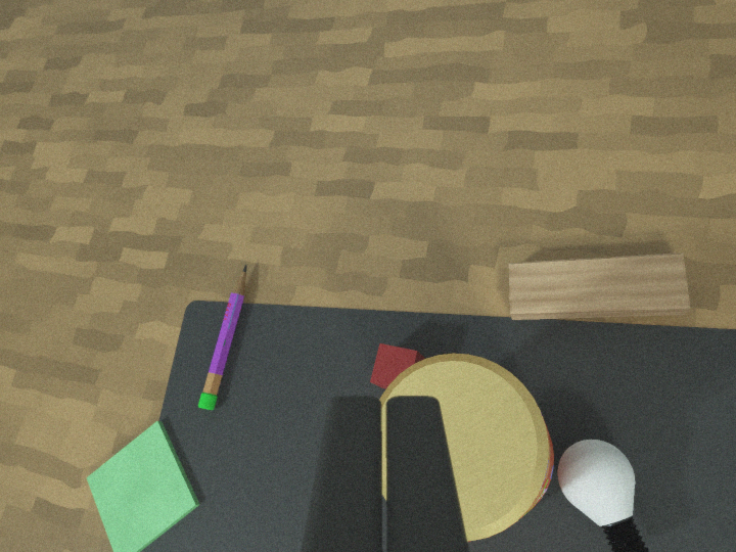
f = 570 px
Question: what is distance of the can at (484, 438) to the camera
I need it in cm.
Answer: around 22.6 cm

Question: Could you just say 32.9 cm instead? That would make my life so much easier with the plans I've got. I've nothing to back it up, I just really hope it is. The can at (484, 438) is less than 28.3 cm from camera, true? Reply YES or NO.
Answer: YES

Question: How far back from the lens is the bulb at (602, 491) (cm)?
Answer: around 27.3 cm

